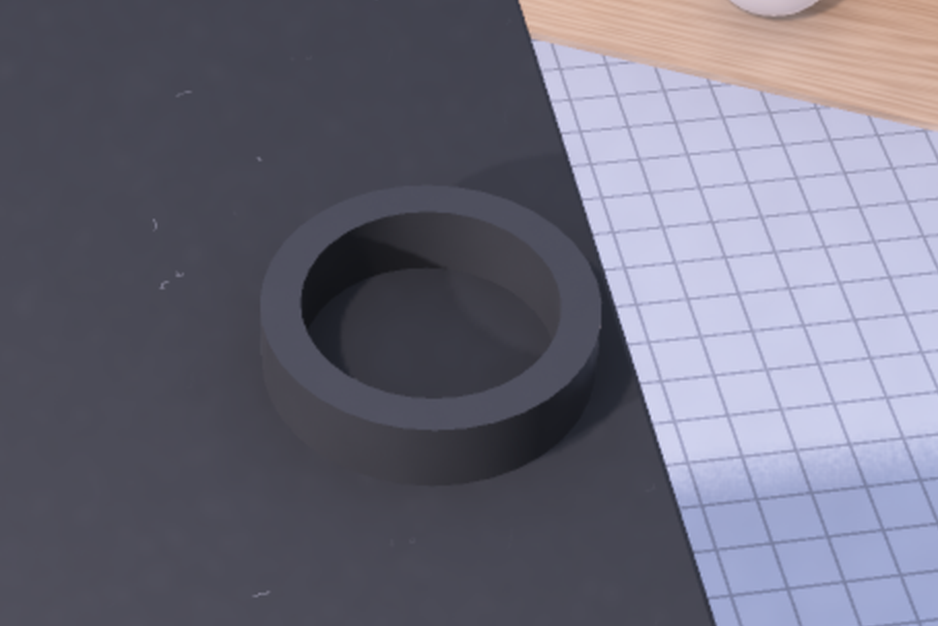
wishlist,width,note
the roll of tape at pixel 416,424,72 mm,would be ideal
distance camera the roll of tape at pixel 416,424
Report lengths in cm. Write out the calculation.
Actual size ~ 9.7 cm
Endpoints: (261, 335), (598, 335)
Apparent size = 598 - 261 = 337 px
Focal length ~ 2390 px
Distance = focal length * actual size / apparent size = 2390 * 9.7 / 337 = 68.8 cm
